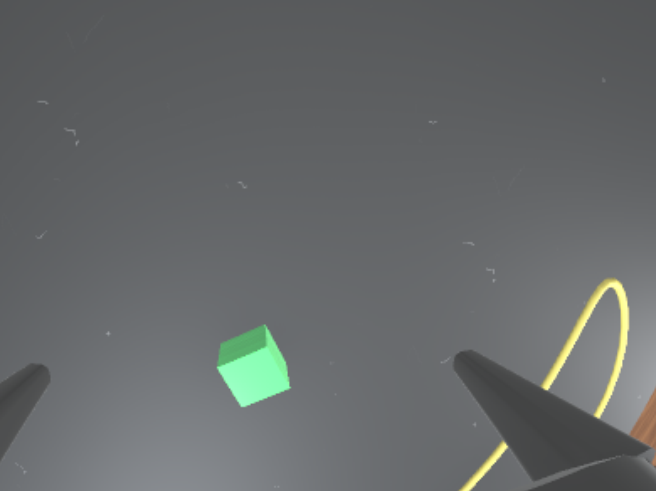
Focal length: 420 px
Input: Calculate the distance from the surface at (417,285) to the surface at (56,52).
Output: 219 mm.
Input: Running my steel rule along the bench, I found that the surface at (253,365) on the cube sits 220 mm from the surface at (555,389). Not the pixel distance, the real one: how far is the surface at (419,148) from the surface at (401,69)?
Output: 40 mm.
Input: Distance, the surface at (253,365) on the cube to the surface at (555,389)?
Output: 220 mm.
